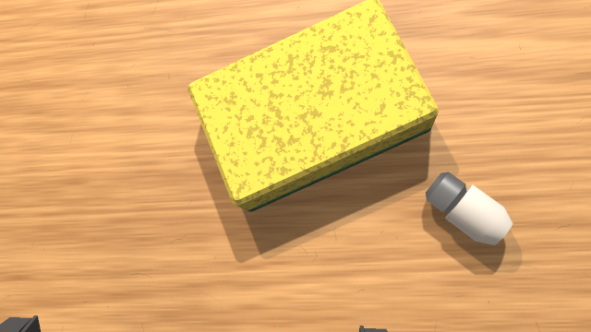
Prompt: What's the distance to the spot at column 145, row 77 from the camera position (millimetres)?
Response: 267 mm

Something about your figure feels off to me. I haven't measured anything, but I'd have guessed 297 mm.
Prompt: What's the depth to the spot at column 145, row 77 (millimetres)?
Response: 267 mm

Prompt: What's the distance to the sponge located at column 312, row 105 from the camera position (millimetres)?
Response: 219 mm

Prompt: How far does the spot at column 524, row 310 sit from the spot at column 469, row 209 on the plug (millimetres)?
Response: 53 mm

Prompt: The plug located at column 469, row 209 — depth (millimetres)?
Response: 206 mm

